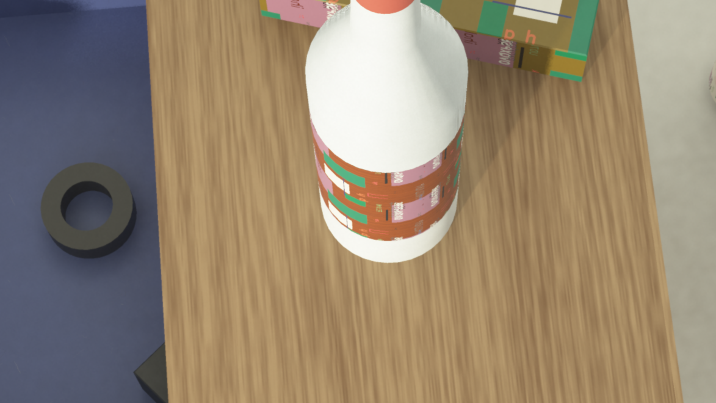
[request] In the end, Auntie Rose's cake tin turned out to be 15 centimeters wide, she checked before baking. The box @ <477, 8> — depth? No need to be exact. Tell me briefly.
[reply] Around 108 centimeters.
